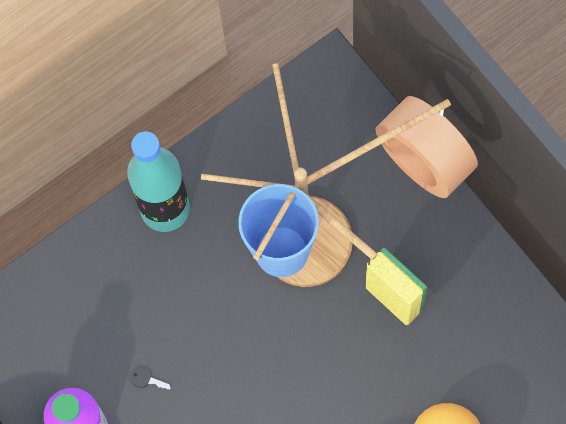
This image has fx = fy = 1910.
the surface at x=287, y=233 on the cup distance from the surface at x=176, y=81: 100 centimeters
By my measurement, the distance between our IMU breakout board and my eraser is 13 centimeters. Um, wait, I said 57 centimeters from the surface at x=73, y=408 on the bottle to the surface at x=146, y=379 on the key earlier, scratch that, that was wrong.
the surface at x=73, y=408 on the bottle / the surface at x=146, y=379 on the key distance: 17 centimeters
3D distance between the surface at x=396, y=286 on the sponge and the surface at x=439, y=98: 30 centimeters
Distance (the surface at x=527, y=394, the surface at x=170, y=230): 46 centimeters
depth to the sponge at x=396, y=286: 211 centimeters
